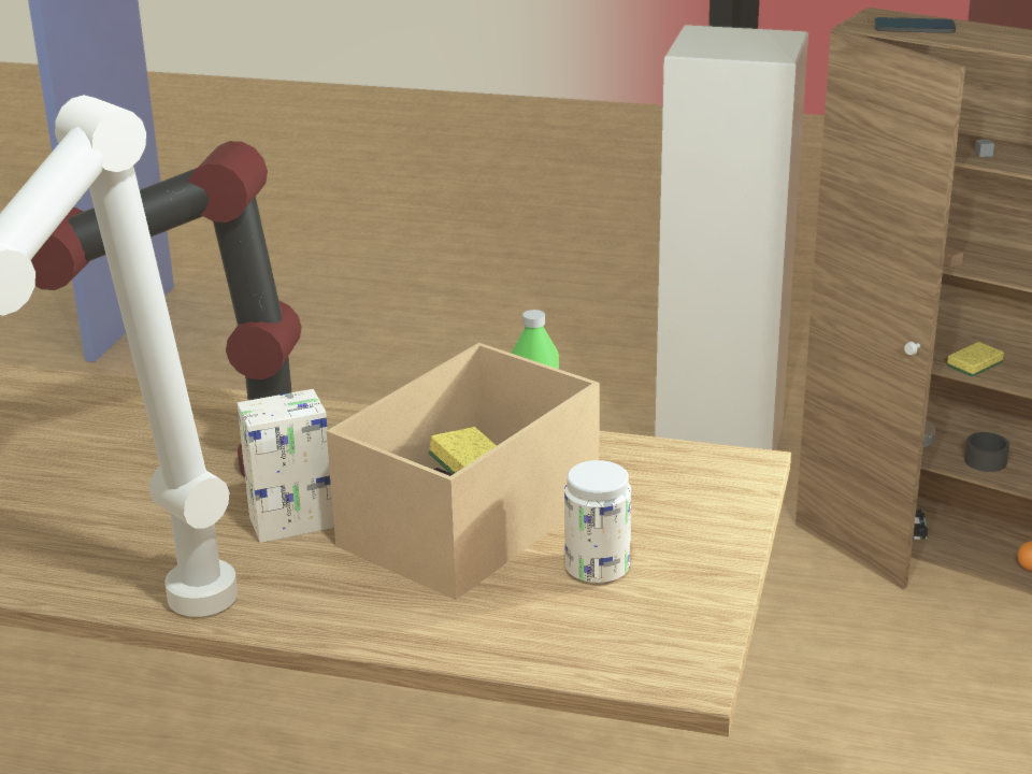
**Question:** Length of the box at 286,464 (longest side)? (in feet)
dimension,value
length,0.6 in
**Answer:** About 0.6 feet, going by the photo. Is 0.6 in a typo?

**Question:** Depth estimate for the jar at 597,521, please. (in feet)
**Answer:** 6.6 feet

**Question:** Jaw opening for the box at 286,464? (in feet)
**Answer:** 0.3 feet

